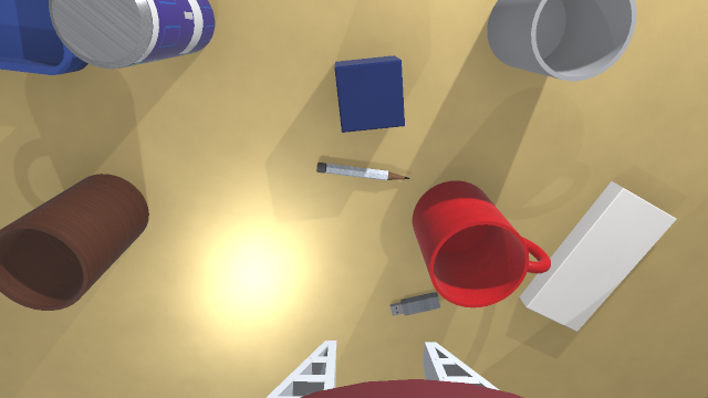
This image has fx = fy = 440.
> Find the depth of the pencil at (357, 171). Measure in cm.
39.6 centimetres
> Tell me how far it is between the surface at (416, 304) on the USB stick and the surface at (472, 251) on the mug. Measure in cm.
8.1 centimetres
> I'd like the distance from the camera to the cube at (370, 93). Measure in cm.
33 centimetres
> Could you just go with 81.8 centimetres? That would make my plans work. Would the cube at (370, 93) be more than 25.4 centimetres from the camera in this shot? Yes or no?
yes
